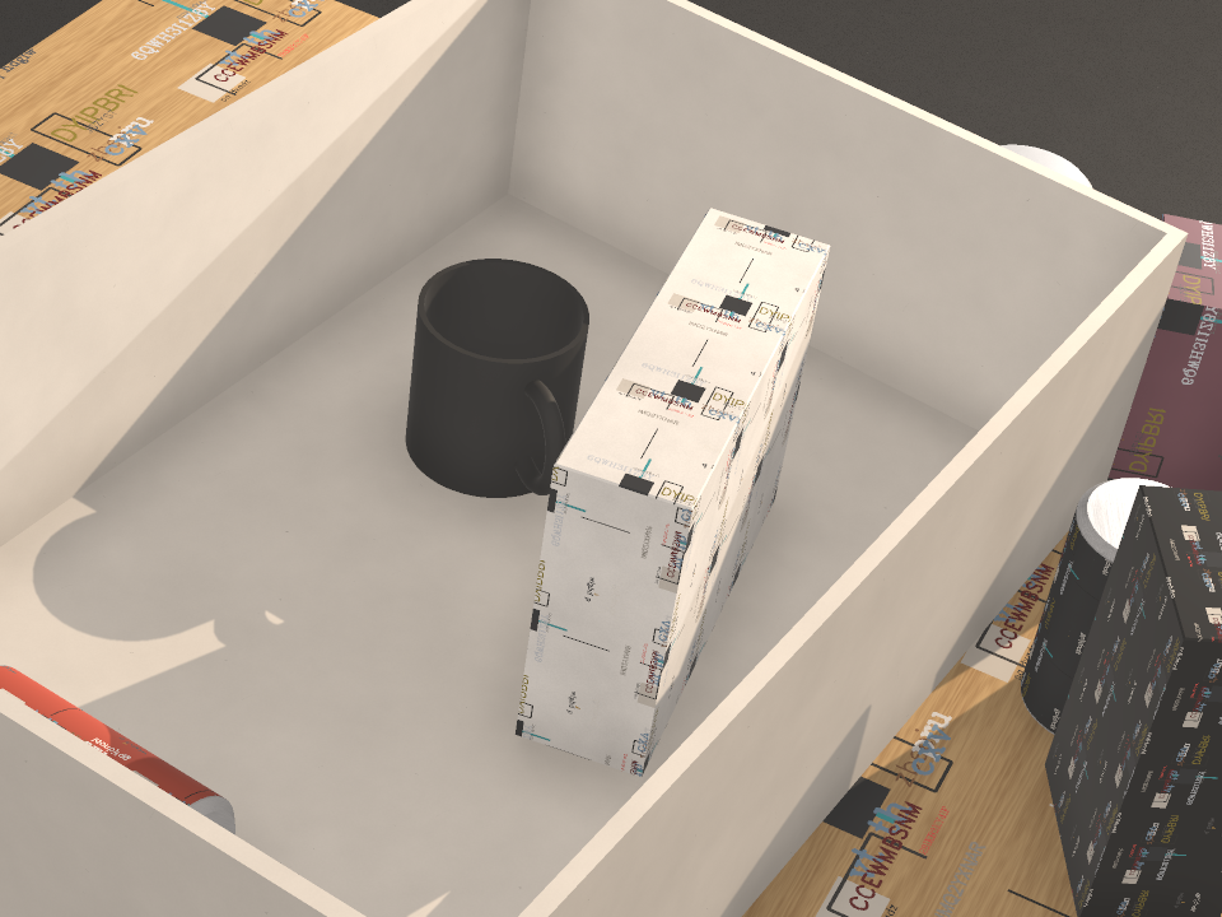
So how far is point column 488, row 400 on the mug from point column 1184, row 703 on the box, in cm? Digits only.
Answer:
38.6
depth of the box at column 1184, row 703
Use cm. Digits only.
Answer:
103.4
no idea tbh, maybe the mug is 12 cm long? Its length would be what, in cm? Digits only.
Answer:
12.1
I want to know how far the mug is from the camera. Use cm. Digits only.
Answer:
122.3
